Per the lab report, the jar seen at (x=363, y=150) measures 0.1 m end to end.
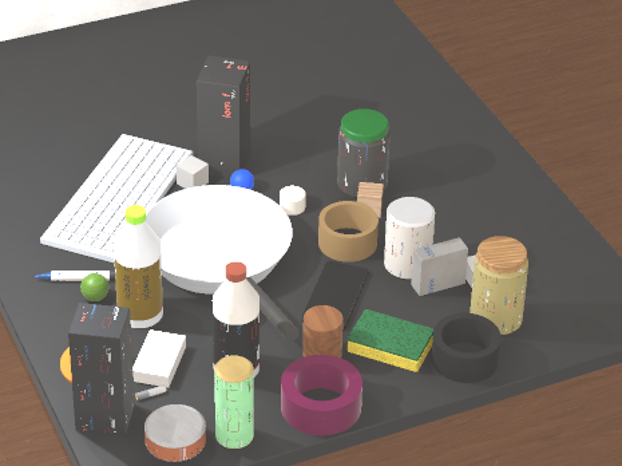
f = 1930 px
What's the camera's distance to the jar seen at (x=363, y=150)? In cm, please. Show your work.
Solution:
True size ≈ 10.0 cm (from the question)
Opposite edges: (362, 181), (365, 109)
Size in pixels = sqrt((365 - 362)^2 + (181 - 109)^2) = 72 px
Depth = focal length * true size / size in pixels = 1930 * 10.0 / 72 = 268.1 cm
